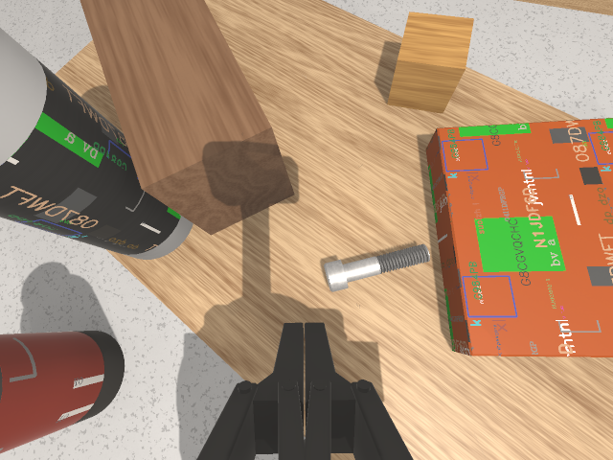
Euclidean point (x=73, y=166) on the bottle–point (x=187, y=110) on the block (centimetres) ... 4.7
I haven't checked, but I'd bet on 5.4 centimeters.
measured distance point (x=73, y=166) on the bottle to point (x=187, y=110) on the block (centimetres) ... 4.7
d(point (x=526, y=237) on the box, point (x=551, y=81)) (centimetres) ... 11.9
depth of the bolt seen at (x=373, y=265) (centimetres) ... 15.2
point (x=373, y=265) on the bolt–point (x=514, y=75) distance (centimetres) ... 15.9
